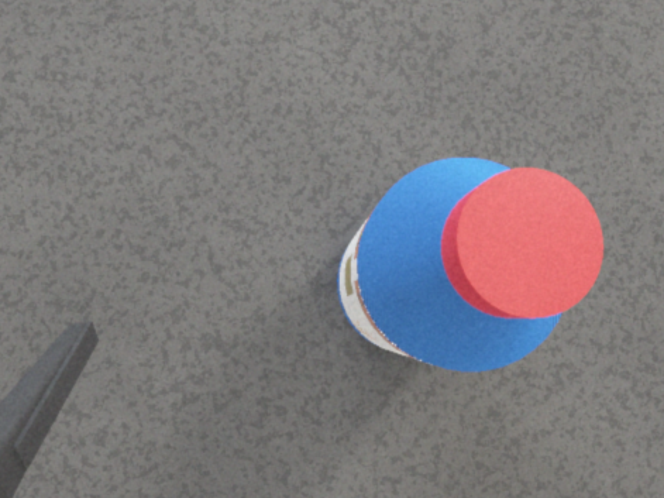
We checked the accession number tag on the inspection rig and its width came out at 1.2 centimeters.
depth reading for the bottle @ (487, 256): 11.7 centimeters
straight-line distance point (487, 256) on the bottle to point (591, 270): 2.1 centimeters
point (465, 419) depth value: 25.4 centimeters
